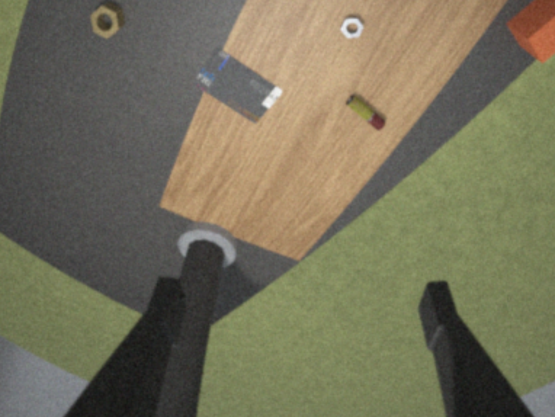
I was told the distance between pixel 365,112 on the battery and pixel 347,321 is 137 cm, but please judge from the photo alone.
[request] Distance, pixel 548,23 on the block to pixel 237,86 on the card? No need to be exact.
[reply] 33 cm
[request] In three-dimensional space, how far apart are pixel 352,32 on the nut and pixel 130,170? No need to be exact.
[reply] 34 cm
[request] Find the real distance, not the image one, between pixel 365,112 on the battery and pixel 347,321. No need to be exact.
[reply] 187 cm
